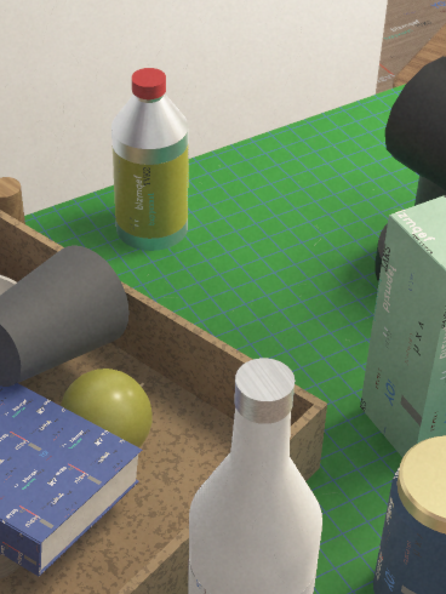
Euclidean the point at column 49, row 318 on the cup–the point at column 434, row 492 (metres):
0.317
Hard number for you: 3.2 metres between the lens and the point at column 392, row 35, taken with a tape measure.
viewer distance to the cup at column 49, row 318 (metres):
0.919
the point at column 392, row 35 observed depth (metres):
3.2
